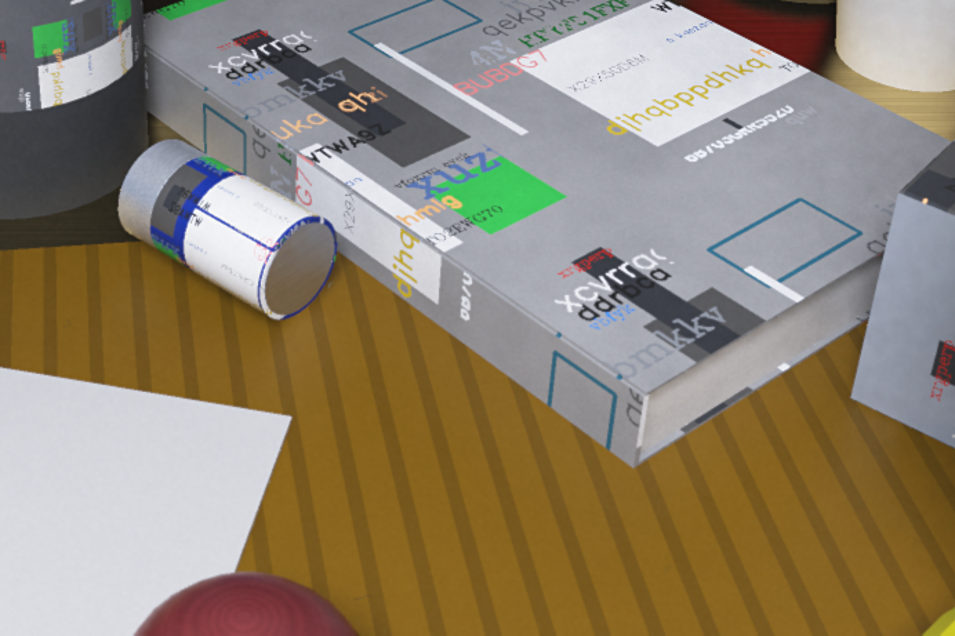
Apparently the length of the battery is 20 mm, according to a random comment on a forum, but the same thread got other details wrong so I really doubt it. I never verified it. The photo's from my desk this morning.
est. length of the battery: 68 mm
